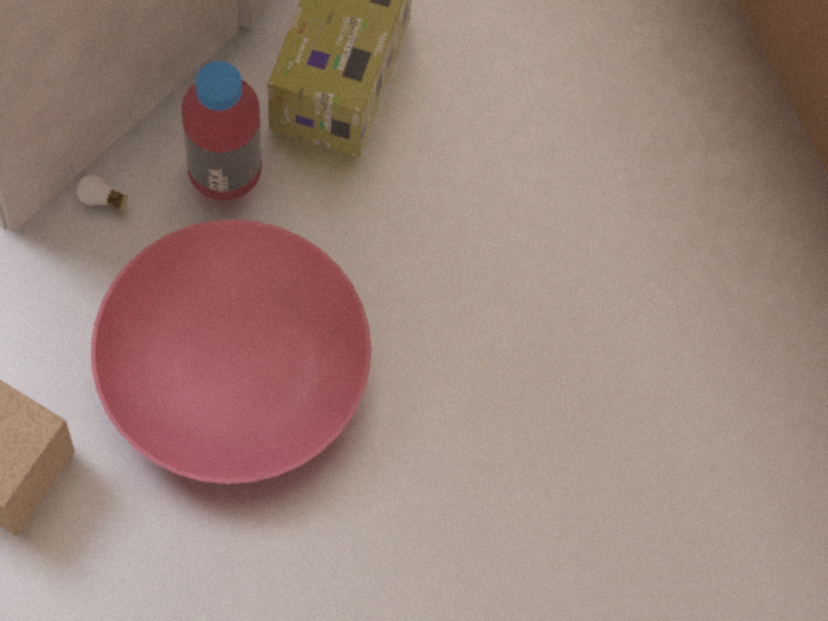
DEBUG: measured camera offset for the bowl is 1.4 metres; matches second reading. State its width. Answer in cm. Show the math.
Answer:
Depth = 140.0 cm (your figure)
Opposite edges: (134, 447), (327, 254)
Size in pixels = sqrt((327 - 134)^2 + (447 - 254)^2) = 273 px
Focal length ≈ 2150 px
Actual size = depth * size in pixels / focal length = 140.0 * 273 / 2150 = 17.8 cm
